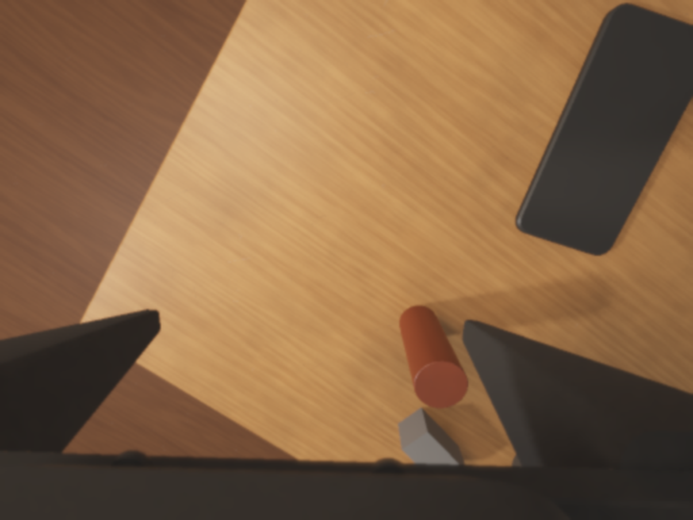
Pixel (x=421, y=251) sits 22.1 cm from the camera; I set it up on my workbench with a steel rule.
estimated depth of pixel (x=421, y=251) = 22.1 cm
